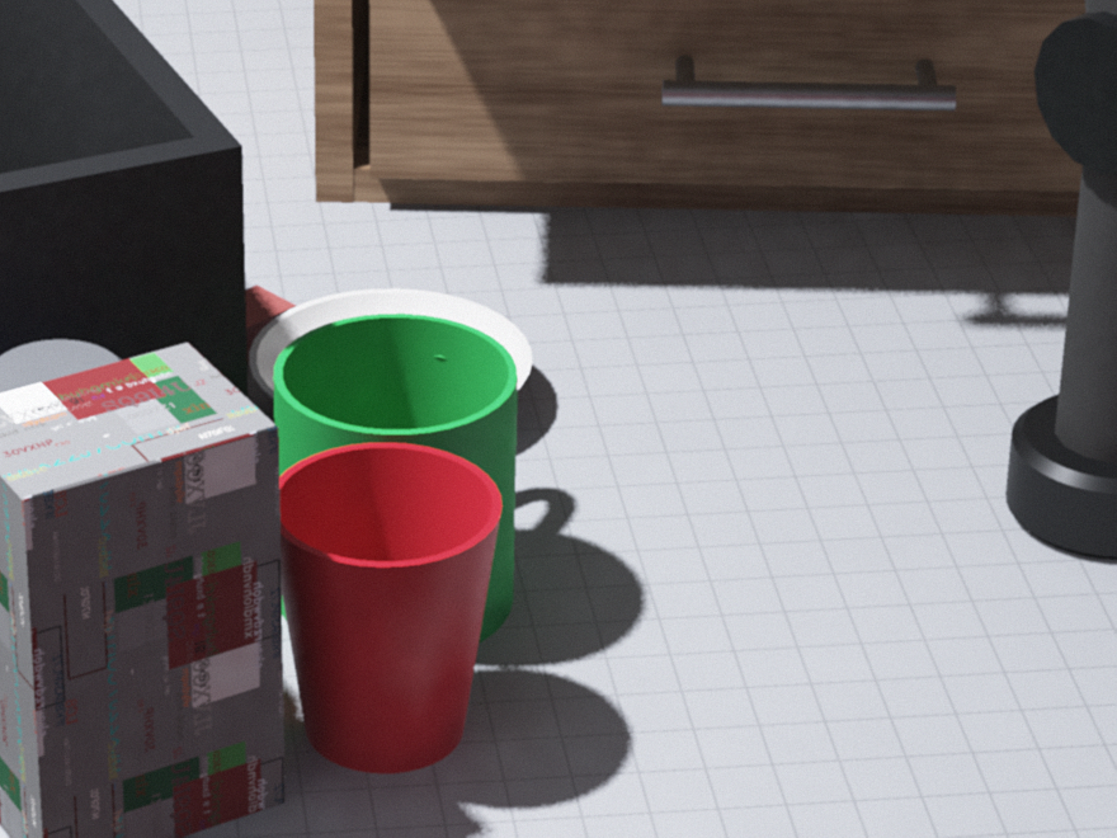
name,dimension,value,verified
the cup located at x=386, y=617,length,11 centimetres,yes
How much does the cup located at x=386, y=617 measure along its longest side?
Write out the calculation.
Real size = 11.0 cm (given)
So the length is 11.0 cm.
